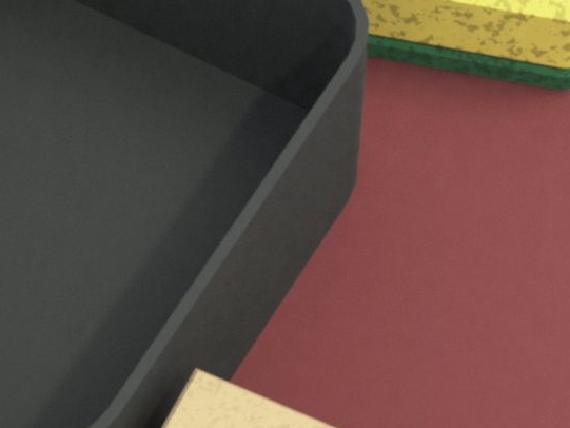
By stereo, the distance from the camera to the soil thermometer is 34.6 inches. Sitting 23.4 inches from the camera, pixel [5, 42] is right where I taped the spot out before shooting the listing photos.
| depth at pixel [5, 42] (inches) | 23.4 |
